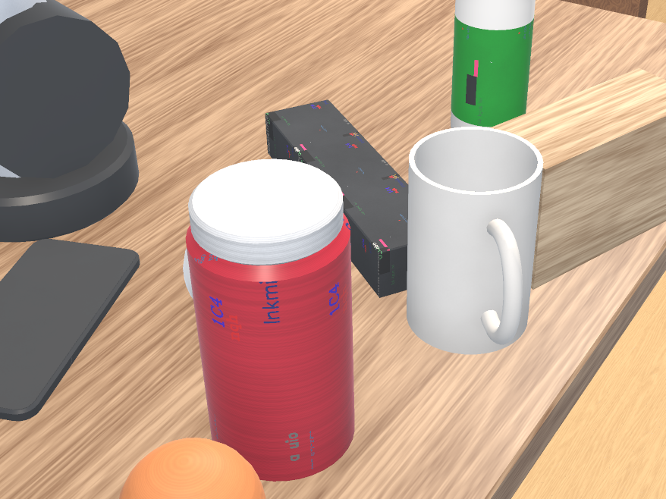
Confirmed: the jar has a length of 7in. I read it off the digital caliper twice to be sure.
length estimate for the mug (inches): 6
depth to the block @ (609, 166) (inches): 29
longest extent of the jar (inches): 7
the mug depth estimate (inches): 25
